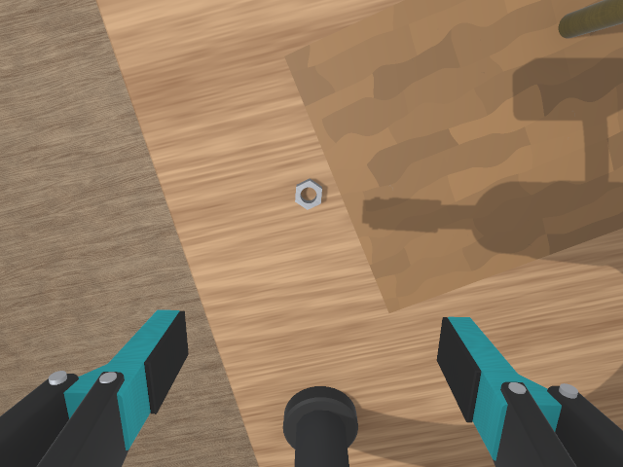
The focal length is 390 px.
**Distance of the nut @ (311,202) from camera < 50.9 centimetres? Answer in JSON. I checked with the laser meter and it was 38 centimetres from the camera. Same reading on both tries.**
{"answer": true}

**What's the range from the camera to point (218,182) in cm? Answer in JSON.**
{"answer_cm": 38.8}

